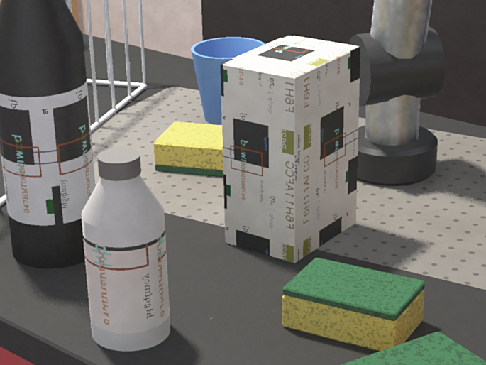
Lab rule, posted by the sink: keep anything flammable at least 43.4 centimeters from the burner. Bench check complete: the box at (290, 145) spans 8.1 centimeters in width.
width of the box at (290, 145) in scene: 8.1 centimeters
